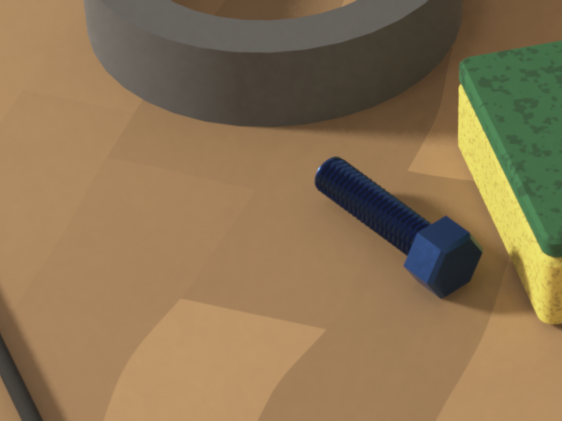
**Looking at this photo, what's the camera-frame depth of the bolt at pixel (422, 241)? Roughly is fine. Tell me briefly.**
That's 53 cm.

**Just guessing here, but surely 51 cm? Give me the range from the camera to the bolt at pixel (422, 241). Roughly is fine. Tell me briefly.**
53 cm from the camera.

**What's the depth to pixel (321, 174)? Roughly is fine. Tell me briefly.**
I'd estimate 55 cm.

